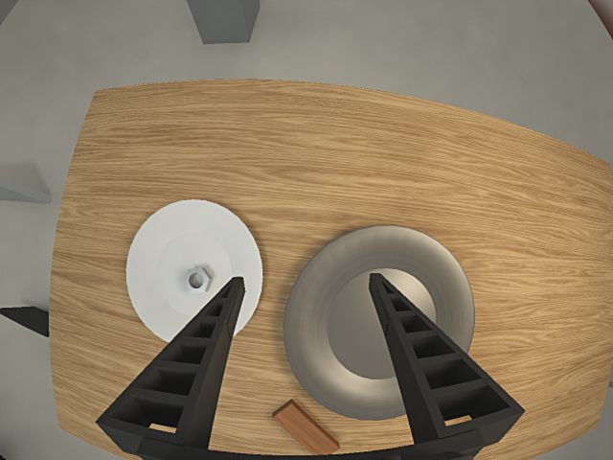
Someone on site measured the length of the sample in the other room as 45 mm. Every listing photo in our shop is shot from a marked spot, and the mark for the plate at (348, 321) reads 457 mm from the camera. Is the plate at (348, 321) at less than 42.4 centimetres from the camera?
no
